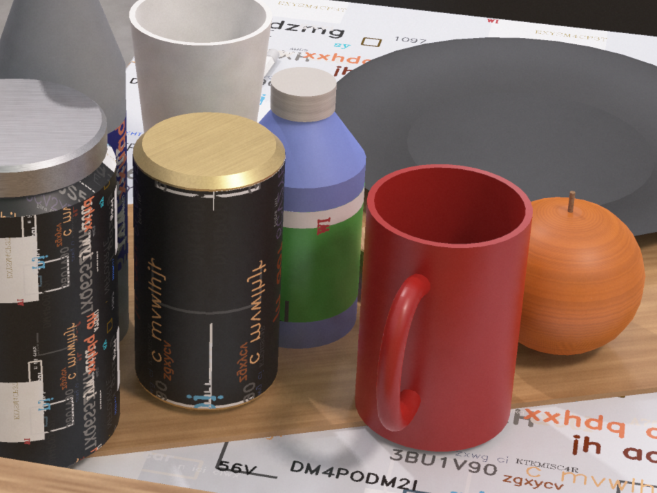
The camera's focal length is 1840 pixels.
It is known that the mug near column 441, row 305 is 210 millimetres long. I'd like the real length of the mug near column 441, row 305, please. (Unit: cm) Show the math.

Physical size = 21.0 cm (given)
Answer: 21.0 cm
